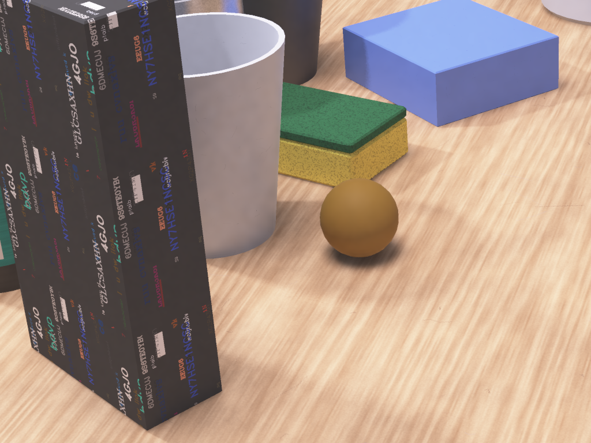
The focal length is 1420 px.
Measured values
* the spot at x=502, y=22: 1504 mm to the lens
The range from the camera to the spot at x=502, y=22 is 1504 mm.
